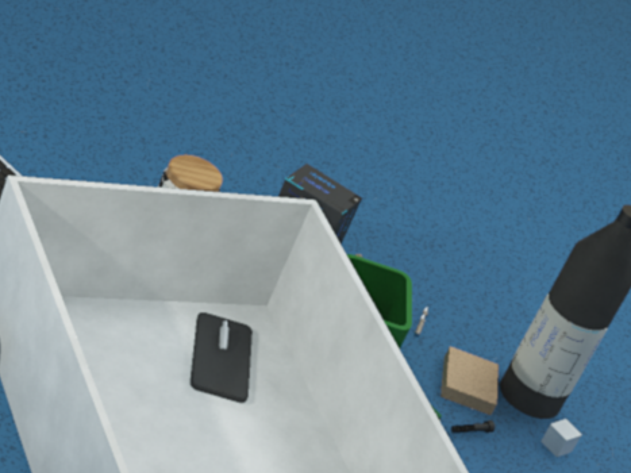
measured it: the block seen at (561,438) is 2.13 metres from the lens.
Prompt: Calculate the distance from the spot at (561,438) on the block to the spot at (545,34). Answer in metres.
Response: 1.13

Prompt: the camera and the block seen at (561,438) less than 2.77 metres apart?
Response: yes

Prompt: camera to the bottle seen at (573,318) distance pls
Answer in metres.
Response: 2.11

